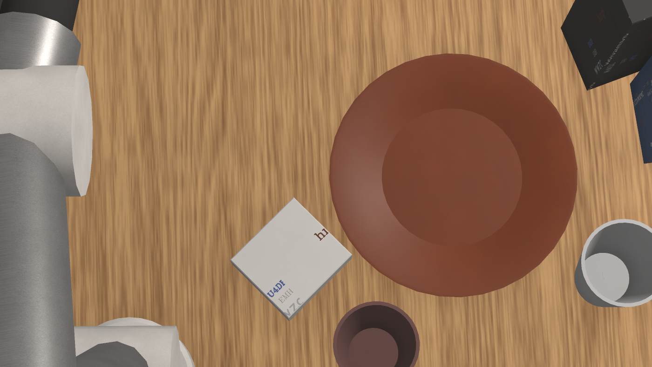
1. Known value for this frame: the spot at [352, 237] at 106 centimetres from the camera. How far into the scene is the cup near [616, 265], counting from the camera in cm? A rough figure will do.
approx. 107 centimetres
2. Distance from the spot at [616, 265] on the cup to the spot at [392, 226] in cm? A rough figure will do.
approx. 16 centimetres
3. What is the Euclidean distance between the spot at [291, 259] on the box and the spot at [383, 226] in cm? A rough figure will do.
approx. 7 centimetres
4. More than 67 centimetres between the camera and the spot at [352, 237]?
yes
